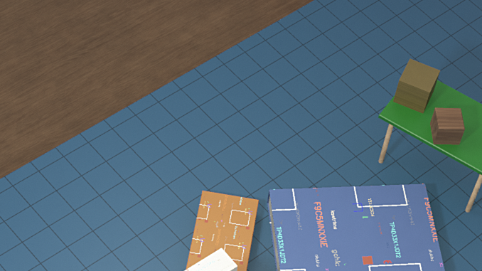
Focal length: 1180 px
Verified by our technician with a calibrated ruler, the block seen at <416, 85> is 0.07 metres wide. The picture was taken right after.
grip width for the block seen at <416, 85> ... 0.07 metres
